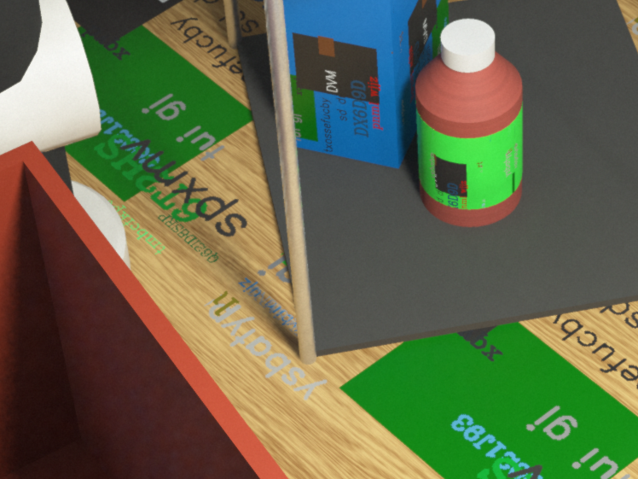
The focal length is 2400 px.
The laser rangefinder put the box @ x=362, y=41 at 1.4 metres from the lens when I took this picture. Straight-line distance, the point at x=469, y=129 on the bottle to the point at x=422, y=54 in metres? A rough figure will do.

around 0.1 metres

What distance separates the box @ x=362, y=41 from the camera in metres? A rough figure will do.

1.4 metres

